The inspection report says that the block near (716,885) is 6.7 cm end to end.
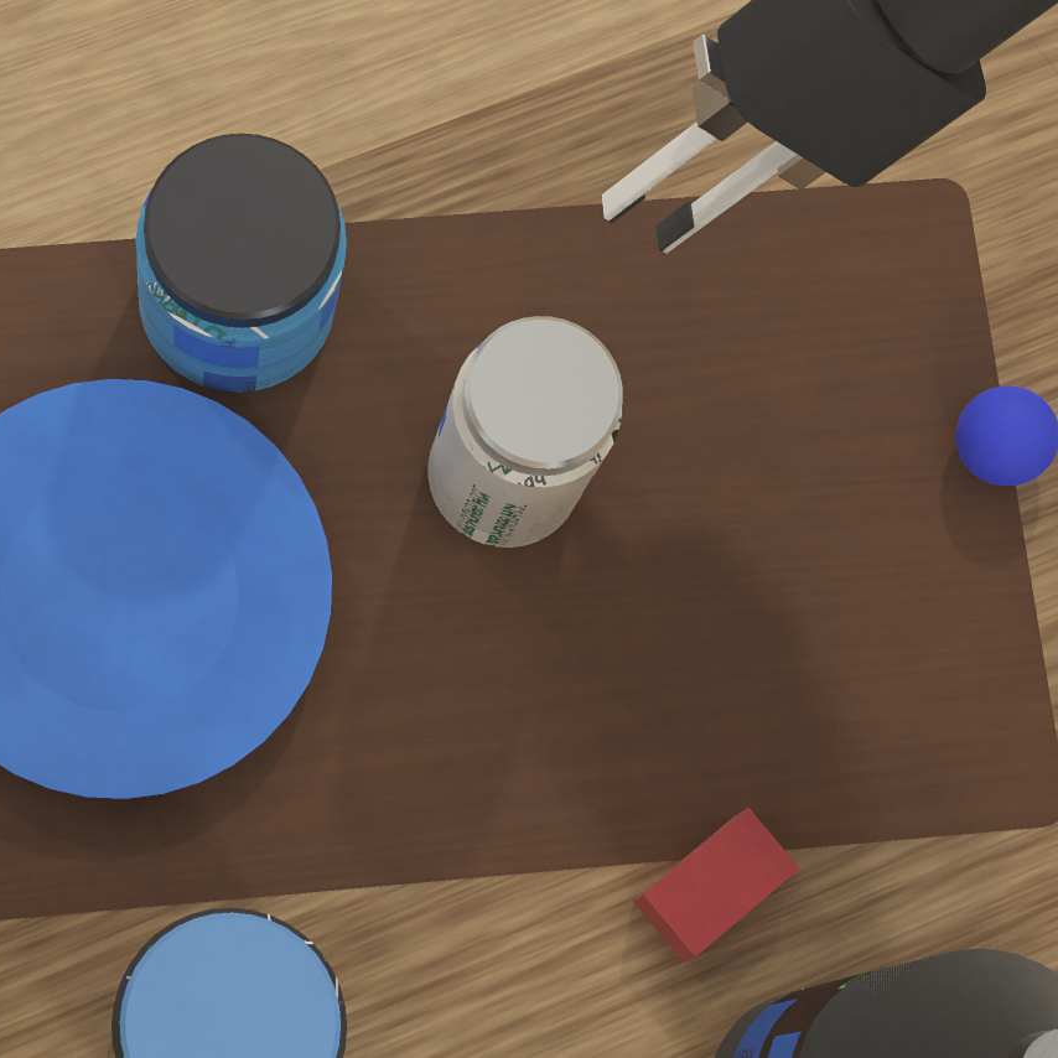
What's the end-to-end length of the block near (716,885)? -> 6.7 cm
